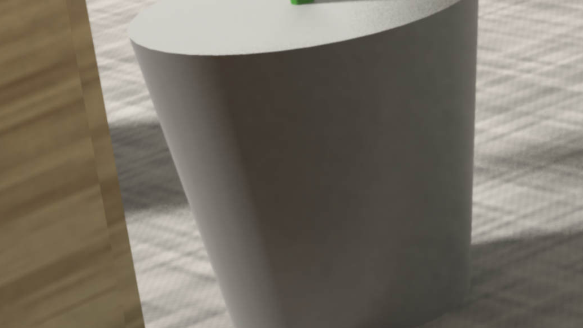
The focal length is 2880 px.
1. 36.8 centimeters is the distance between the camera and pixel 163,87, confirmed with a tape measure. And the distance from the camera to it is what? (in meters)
From what you told me, 0.368 m.
